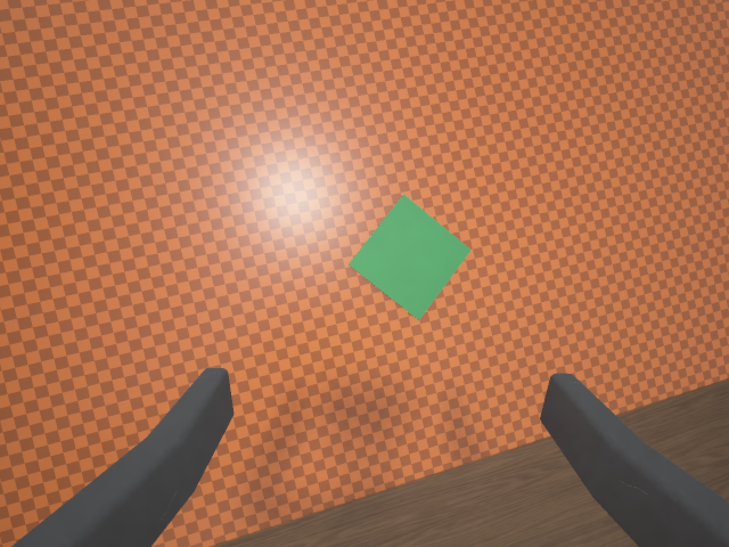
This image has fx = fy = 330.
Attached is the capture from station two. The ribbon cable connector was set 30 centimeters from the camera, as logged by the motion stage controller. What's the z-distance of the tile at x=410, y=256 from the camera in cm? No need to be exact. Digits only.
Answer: 27
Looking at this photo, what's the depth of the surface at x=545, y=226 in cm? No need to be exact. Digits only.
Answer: 29
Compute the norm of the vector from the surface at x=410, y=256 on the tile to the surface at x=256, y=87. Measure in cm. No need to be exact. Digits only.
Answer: 19
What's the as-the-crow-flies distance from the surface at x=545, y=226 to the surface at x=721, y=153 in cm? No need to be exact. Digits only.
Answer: 20
